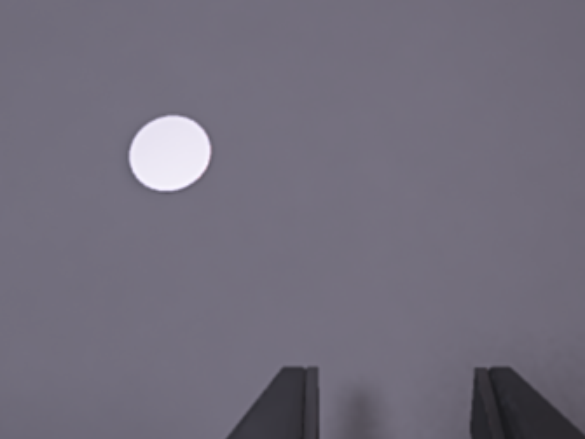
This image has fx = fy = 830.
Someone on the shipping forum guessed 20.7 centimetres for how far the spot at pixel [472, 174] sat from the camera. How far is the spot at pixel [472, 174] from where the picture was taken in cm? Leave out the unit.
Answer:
23.3
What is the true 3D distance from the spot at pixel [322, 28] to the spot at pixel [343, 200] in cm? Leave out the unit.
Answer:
5.6
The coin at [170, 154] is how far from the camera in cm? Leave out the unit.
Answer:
24.2
